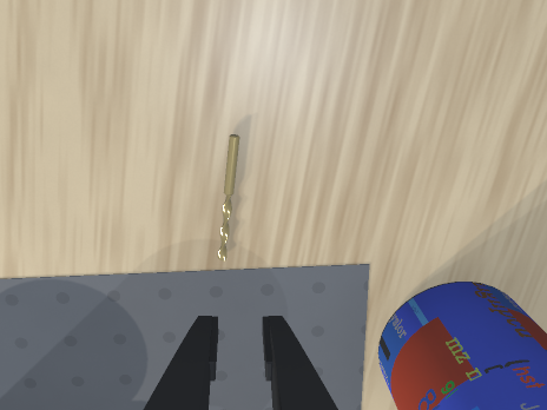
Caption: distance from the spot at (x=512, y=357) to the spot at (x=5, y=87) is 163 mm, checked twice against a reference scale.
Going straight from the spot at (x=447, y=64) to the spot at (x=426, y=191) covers 40 mm.
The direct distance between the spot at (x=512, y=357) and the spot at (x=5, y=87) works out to 163 mm.
